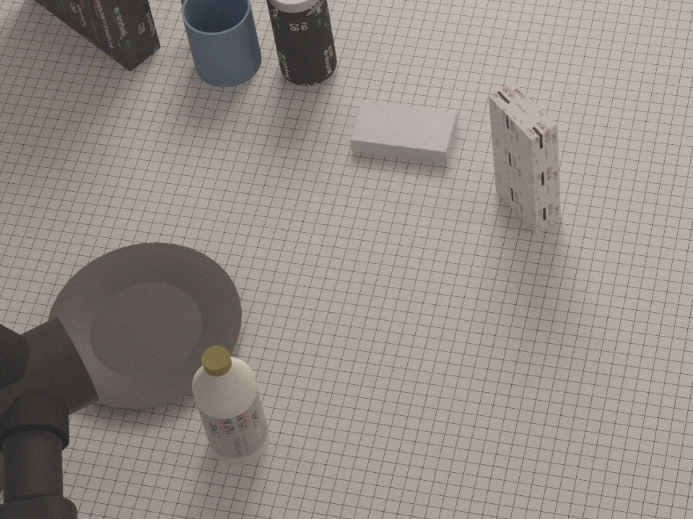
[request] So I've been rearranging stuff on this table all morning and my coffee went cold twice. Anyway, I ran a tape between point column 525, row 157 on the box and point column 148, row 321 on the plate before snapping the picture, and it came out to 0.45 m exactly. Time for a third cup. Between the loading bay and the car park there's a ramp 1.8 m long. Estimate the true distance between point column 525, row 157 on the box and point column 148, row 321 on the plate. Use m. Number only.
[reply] 0.45
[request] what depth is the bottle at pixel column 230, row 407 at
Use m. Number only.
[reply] 2.06
